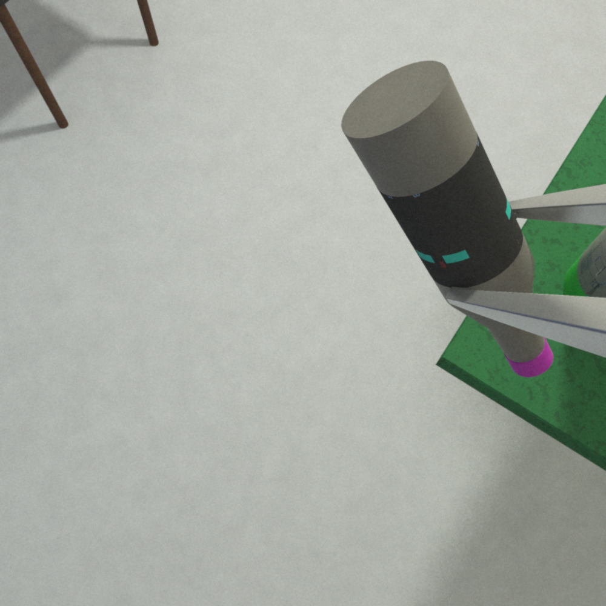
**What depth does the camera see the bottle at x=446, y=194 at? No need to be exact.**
Along the camera's viewing axis, the bottle at x=446, y=194 is 34 centimeters out.

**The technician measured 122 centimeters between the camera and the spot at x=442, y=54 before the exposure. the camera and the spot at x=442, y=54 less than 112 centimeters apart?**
no

